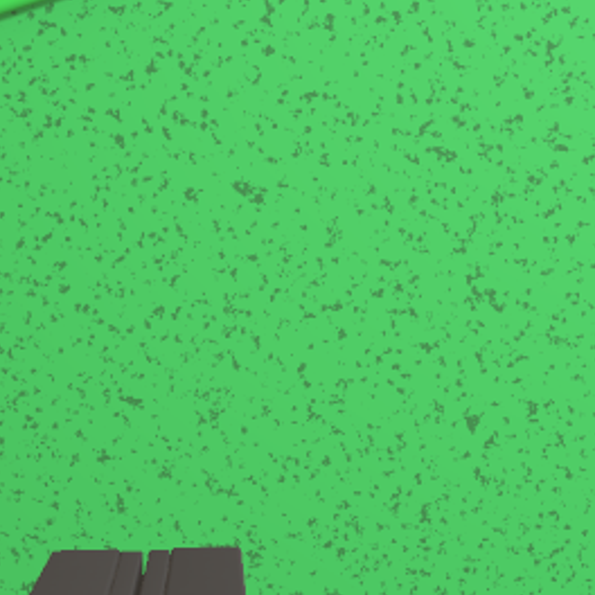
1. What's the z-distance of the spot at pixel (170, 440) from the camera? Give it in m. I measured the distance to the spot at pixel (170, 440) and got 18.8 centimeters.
0.188m.
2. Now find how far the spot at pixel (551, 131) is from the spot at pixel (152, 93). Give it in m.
0.073m.
